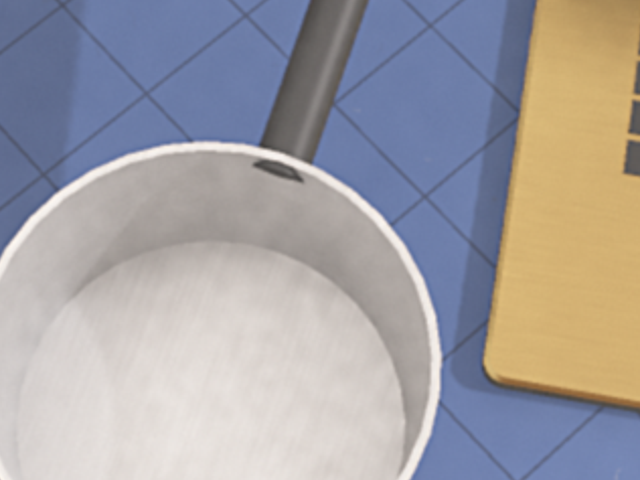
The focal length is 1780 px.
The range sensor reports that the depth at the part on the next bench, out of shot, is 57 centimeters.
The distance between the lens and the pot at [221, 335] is 74 centimeters.
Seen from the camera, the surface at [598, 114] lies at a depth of 77 centimeters.
